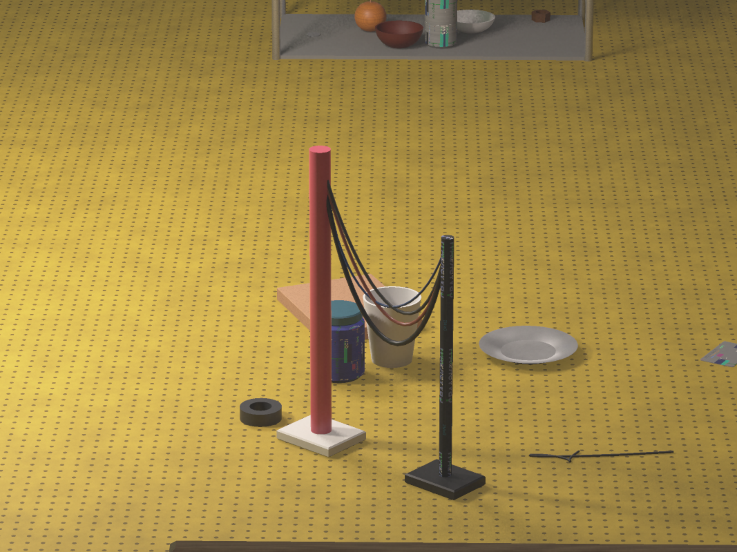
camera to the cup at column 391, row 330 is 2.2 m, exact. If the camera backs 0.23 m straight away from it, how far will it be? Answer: 2.43 m
